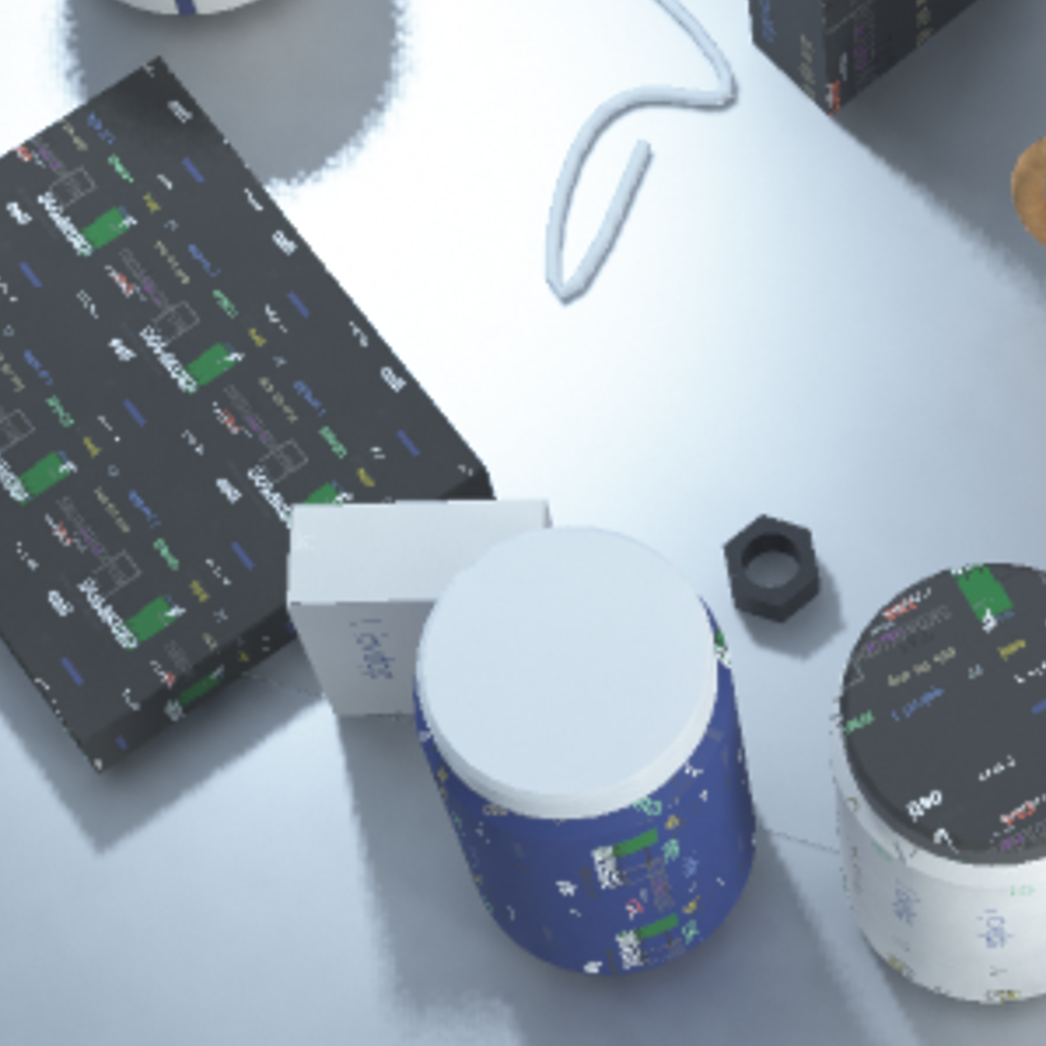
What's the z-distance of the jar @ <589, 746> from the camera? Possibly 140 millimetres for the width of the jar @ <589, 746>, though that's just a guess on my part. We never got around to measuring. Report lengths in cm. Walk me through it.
Real size ≈ 7.6 cm
Edge pixels: (443, 798), (735, 701)
Size in the image = sqrt((735 - 443)^2 + (798 - 701)^2) = 308 px
Focal length ≈ 3740 px
Depth = focal length * real size / size in the image = 3740 * 7.6 / 308 = 92.3 cm
